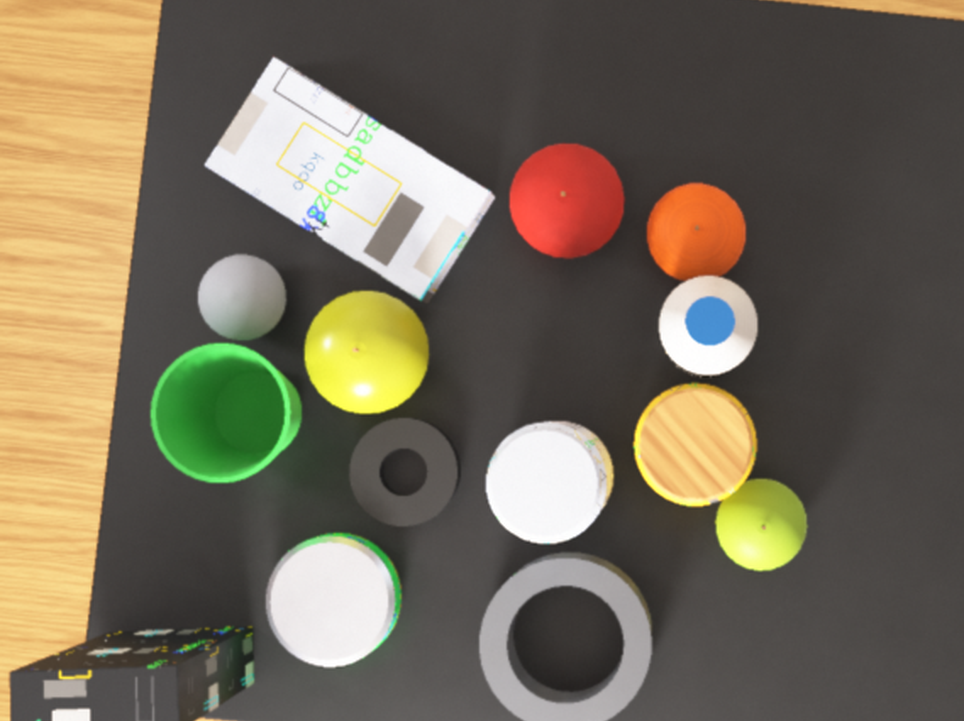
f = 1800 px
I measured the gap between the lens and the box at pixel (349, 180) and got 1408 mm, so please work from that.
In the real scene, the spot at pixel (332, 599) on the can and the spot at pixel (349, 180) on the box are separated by 327 mm, point to point.
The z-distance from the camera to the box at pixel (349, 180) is 1408 mm.
